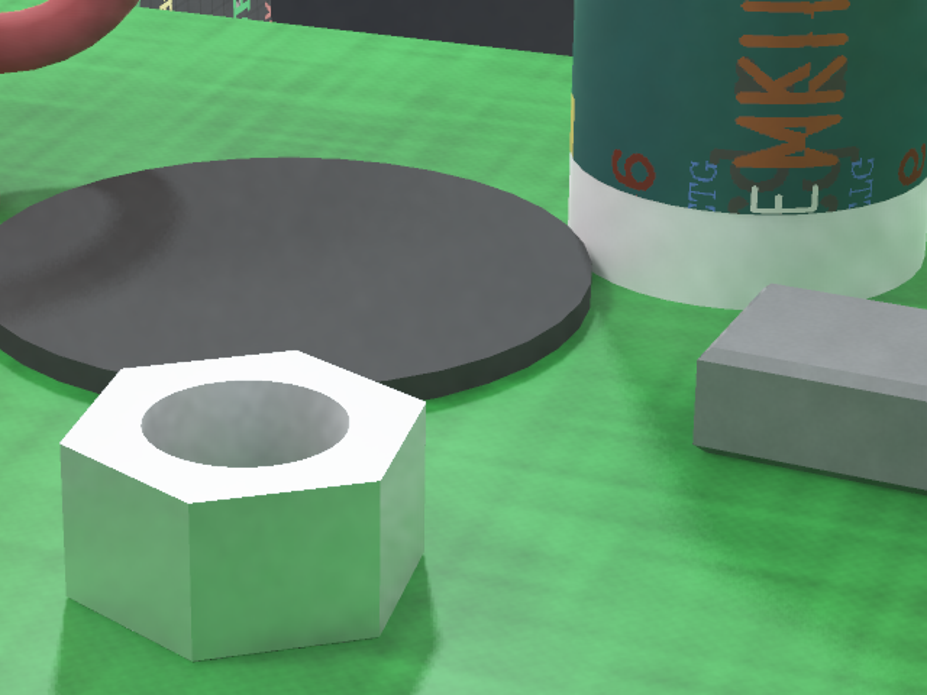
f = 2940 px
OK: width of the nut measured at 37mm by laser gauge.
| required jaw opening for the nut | 37mm |
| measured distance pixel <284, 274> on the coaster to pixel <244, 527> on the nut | 93mm |
